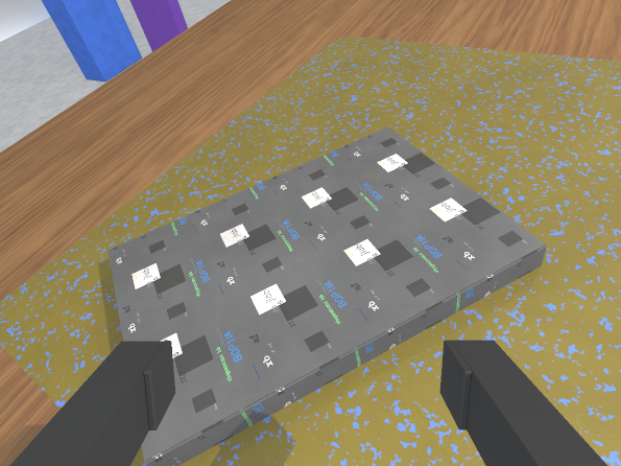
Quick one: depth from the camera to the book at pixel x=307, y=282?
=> 25.7 cm
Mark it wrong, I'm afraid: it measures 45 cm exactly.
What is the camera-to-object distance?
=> 45 cm
